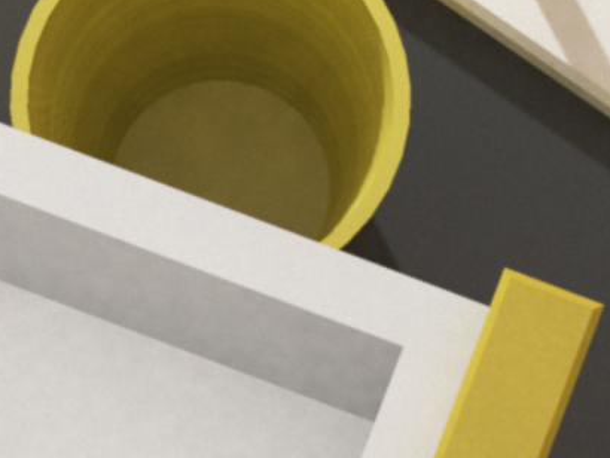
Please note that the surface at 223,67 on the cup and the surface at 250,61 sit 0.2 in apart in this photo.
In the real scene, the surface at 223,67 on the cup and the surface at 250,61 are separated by 0.2 in, point to point.
